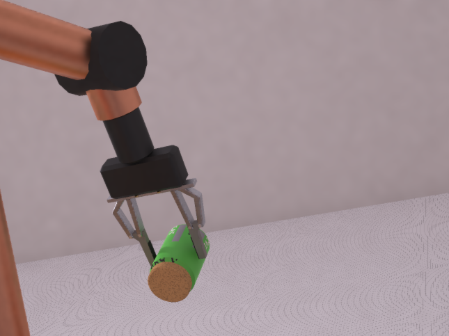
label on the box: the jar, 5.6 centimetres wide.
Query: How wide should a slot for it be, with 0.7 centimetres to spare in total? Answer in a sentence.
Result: It works out to 6.3 centimetres.
